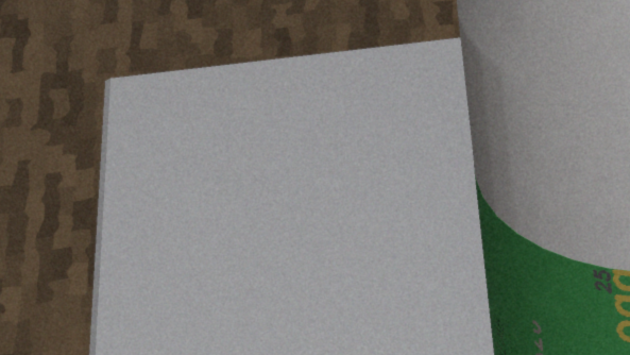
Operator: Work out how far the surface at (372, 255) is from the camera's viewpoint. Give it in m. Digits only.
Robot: 0.748
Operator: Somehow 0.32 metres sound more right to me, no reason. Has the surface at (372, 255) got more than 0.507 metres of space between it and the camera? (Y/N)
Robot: Y
